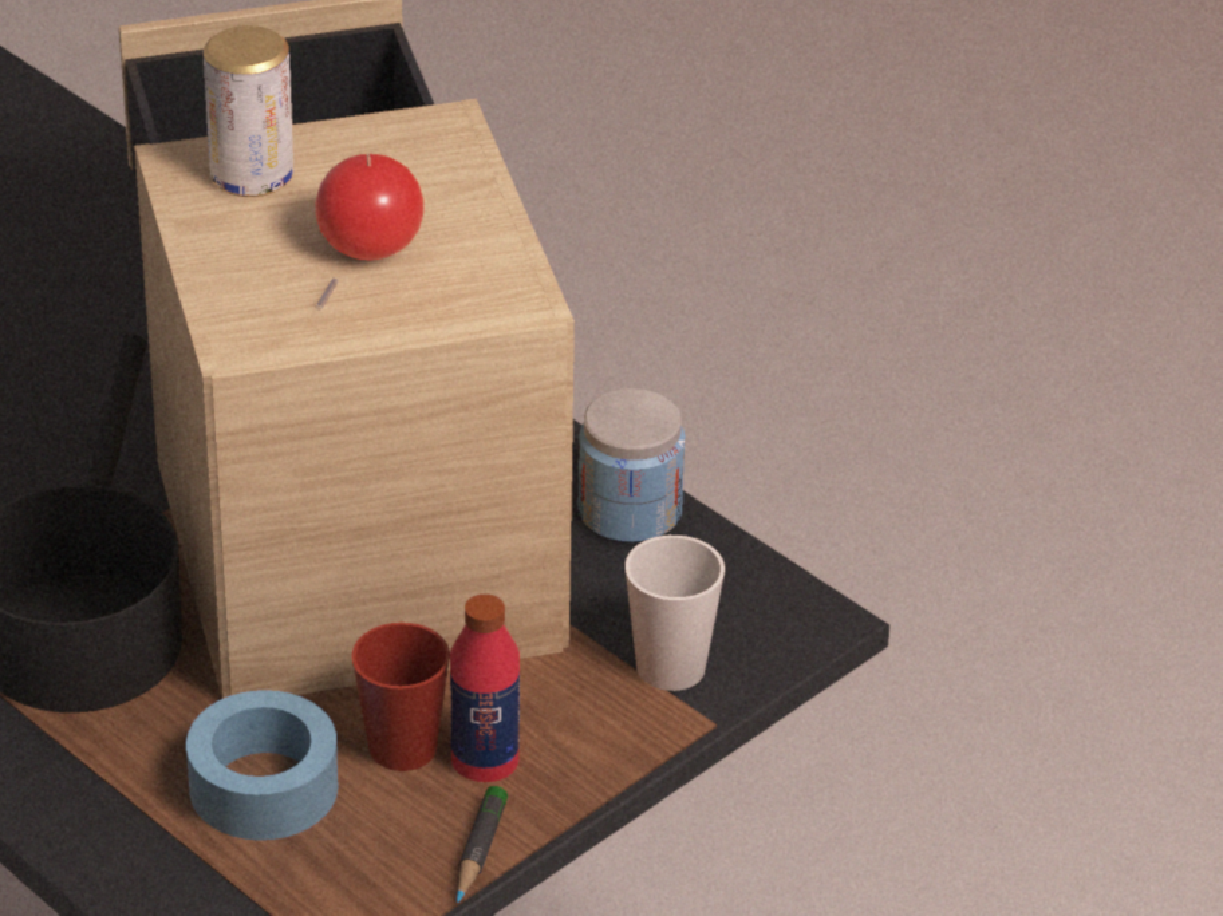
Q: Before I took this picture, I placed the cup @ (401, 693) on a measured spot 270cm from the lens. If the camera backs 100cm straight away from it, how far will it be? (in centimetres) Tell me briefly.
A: That comes to 370cm.
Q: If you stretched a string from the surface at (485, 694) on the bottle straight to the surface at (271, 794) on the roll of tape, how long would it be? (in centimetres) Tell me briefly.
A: Straight line: 18cm.
